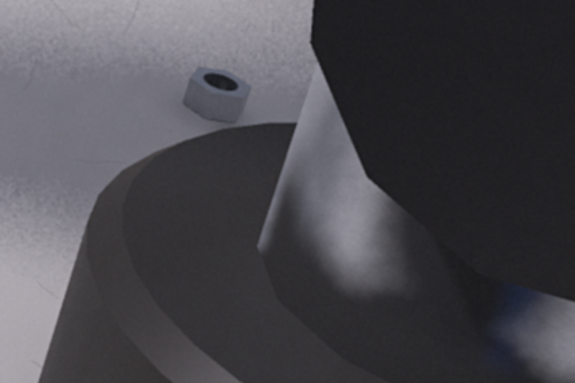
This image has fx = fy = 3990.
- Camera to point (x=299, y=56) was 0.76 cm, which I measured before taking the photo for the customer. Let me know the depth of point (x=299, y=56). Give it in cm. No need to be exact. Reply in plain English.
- Roughly 70 cm. The 0.76 cm figure must have the wrong number or unit.
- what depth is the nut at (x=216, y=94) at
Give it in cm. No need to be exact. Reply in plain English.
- Maybe 66 cm.
